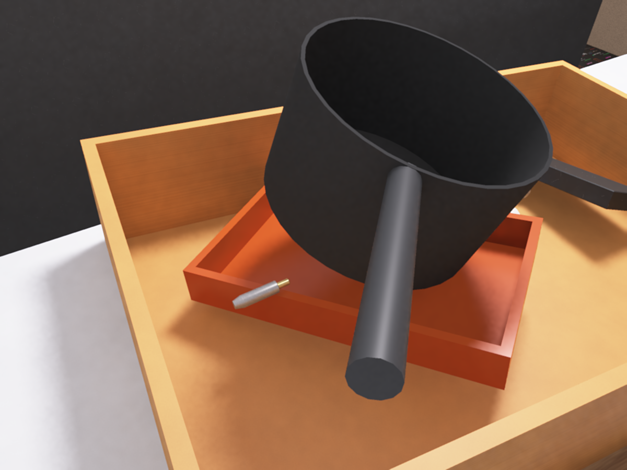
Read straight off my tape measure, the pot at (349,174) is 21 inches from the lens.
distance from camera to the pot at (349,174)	21 inches
